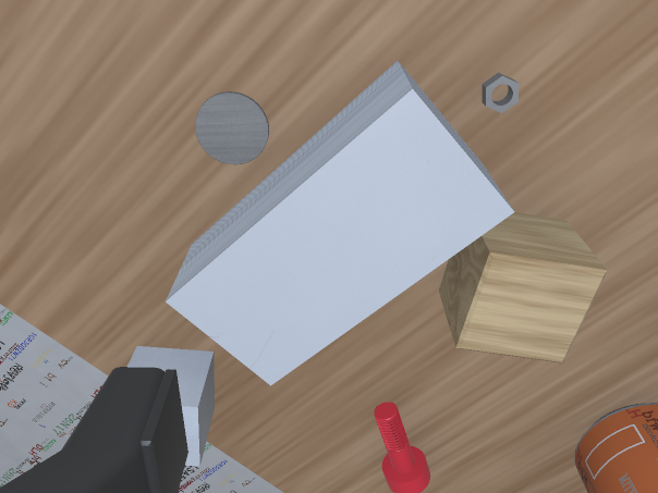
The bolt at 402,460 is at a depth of 23cm.
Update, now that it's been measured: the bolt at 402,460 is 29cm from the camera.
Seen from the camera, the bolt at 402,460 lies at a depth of 29cm.
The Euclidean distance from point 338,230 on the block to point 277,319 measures 4cm.
